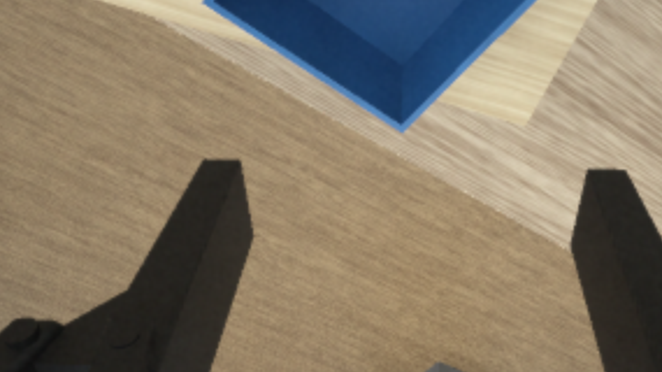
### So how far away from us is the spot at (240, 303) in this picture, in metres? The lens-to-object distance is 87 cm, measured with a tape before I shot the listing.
0.87 meters

